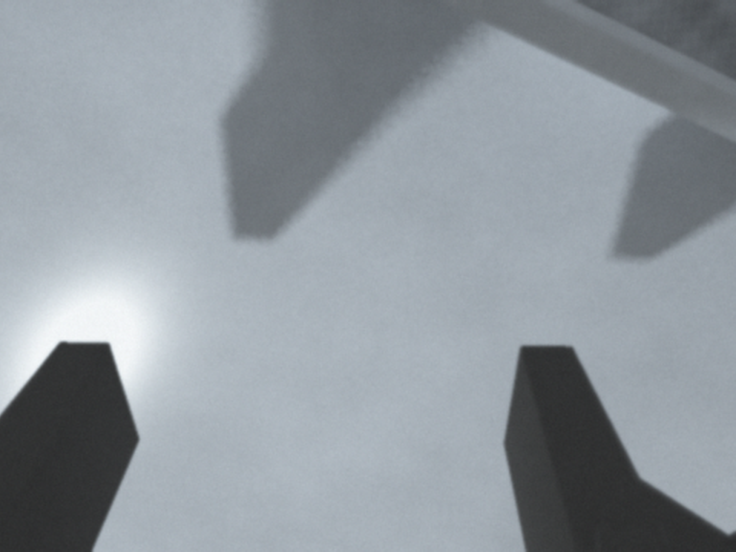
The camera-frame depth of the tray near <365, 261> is 116 millimetres.
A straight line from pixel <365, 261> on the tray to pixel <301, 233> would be 13 millimetres long.
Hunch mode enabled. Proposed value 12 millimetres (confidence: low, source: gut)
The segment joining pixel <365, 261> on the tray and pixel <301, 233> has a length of 13 millimetres.
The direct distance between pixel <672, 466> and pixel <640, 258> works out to 57 millimetres.
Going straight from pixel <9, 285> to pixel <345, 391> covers 71 millimetres.
